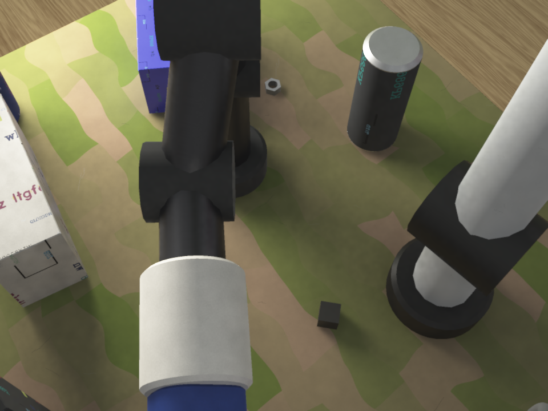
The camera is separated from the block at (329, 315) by 574 mm.
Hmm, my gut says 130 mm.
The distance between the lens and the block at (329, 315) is 574 mm.
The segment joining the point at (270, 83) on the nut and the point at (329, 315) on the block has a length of 274 mm.
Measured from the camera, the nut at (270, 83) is 712 mm away.
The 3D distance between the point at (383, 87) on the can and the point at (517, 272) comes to 218 mm.
